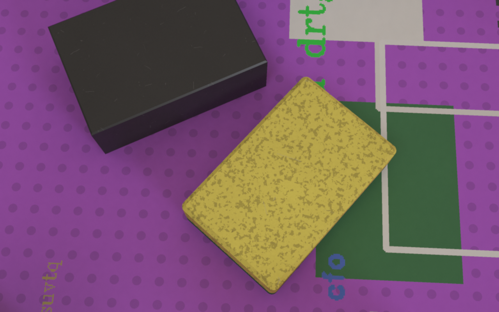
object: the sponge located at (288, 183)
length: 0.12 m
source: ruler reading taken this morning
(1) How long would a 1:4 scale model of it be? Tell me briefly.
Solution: That would be 0.03 m.
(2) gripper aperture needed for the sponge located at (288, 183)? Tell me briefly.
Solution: 0.077 m
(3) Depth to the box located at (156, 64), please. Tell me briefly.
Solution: It's 0.398 m away.
